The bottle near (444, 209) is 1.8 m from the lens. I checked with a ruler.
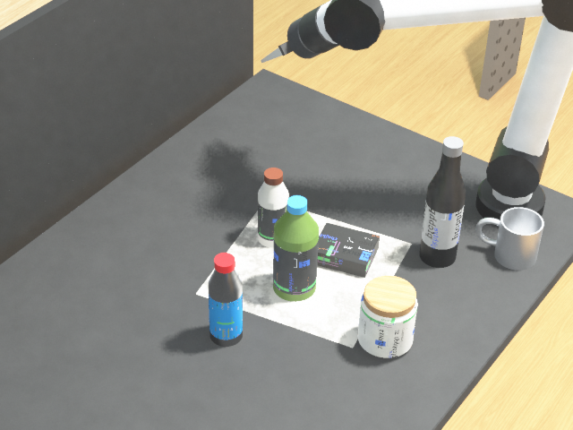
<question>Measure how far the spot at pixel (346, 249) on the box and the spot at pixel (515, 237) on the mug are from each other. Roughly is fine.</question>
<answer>About 0.3 m.</answer>
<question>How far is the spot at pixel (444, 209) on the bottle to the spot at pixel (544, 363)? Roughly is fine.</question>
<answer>About 1.1 m.</answer>
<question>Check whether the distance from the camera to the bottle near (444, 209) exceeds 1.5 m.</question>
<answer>Yep.</answer>
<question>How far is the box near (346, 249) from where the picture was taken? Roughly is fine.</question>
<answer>About 1.9 m.</answer>
